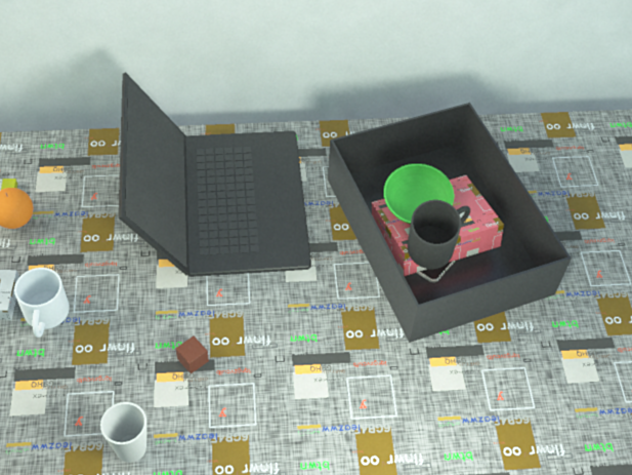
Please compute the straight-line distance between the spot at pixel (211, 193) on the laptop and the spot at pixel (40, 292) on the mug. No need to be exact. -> 0.4 meters
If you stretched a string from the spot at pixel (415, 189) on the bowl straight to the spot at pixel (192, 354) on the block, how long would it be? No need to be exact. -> 0.5 meters
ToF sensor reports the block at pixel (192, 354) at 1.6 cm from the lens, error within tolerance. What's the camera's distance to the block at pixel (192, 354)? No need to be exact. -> That 1.6 cm doesn't fit this picture. I'd estimate 1.6 meters.
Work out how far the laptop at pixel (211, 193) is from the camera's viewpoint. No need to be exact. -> 1.9 meters
